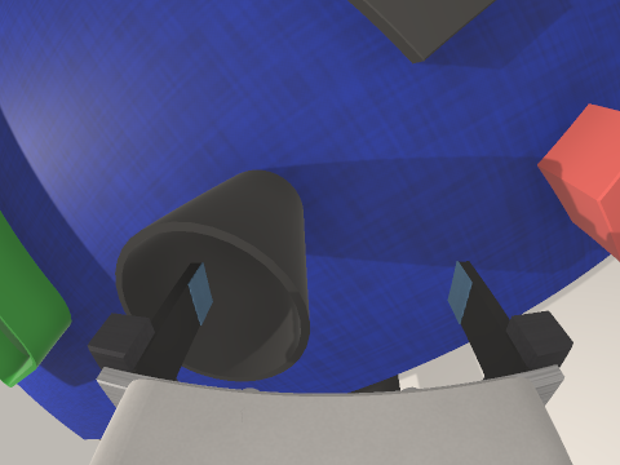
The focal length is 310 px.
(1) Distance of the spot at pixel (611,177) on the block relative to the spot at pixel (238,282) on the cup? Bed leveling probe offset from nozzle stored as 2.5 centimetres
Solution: 19.7 centimetres
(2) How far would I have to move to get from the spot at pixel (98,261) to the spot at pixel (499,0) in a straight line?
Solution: 32.3 centimetres
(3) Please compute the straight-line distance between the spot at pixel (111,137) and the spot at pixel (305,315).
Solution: 16.6 centimetres
